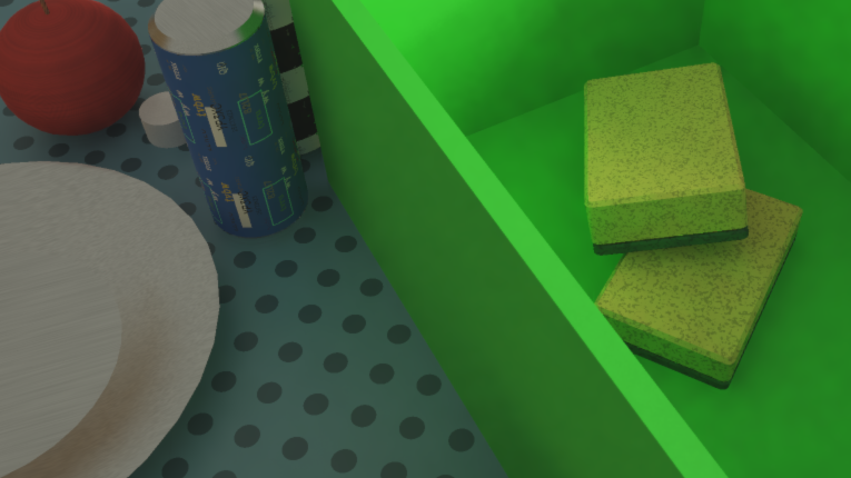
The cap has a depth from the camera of 592 mm.
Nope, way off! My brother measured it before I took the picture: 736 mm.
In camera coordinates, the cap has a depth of 736 mm.
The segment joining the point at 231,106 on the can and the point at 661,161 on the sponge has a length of 256 mm.
